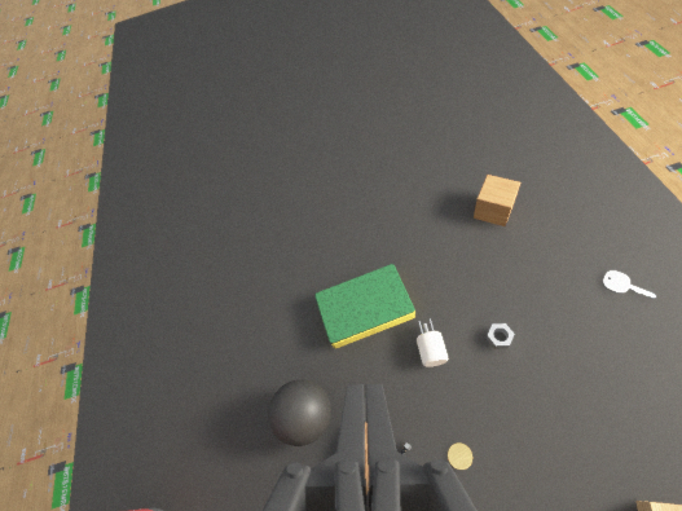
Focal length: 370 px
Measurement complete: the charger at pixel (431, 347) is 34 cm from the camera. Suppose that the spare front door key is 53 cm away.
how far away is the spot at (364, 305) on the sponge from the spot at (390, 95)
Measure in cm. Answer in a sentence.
It comes to 35 cm.
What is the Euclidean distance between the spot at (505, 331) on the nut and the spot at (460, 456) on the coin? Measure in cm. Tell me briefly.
Straight line: 12 cm.
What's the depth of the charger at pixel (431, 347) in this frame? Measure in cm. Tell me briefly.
34 cm.
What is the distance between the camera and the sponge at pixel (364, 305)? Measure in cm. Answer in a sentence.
The camera is 38 cm from the sponge at pixel (364, 305).
